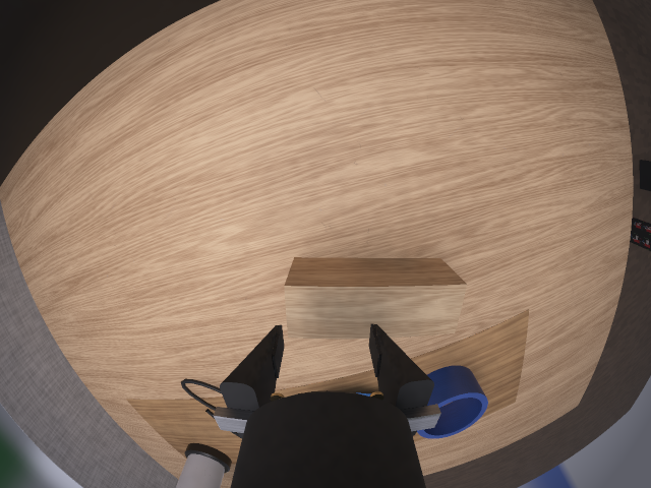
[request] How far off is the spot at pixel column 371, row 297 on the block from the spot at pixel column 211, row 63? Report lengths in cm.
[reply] 23.9
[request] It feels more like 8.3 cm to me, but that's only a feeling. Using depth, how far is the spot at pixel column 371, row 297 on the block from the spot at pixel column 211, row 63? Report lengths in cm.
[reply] 23.9
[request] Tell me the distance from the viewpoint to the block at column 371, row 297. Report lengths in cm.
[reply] 18.7
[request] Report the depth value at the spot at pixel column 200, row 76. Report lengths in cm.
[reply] 19
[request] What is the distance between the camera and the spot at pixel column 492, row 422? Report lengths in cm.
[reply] 32.8
